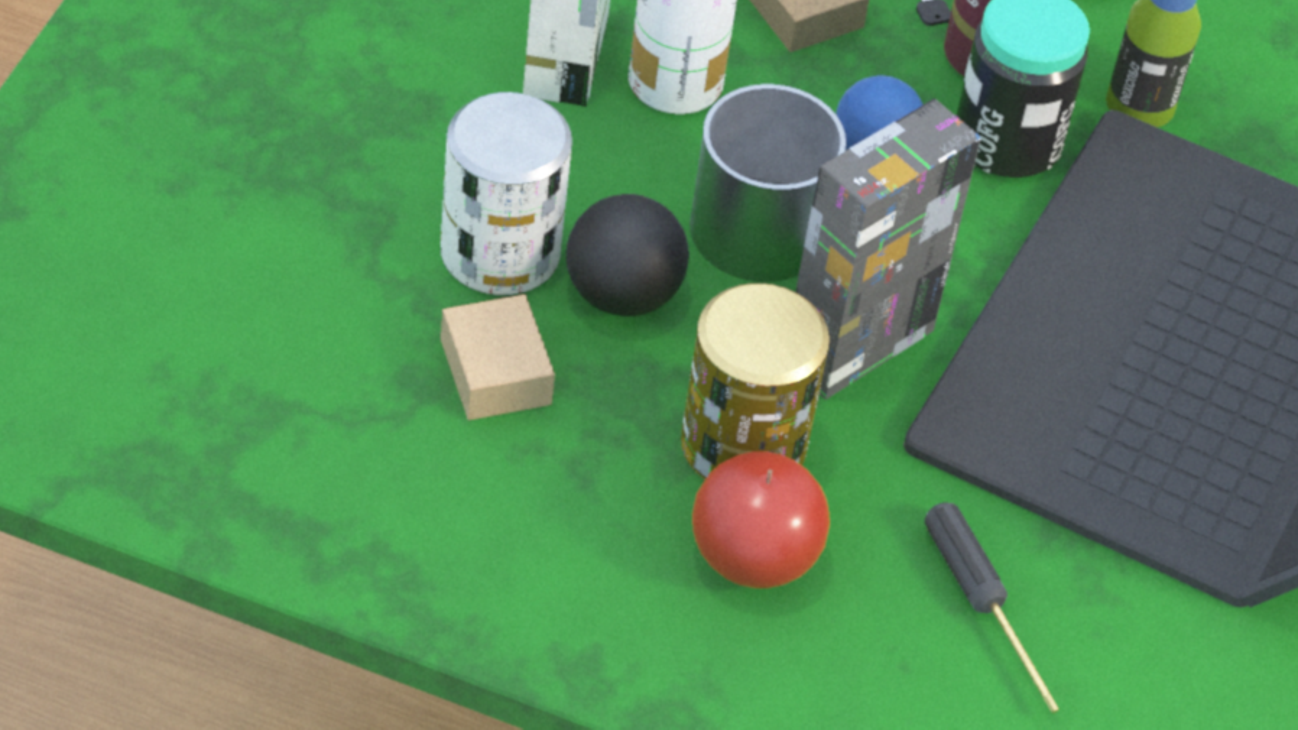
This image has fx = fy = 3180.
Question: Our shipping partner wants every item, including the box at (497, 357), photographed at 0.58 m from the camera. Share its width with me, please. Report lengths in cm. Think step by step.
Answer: Depth ≈ 187.9 cm
Edges: (450, 365), (544, 348)
Size in pixels = √((544 − 450)² + (365 − 348)²) = 96 px
Physical size = depth × size in pixels / focal length = 187.9 × 96 / 3180 = 5.7 cm
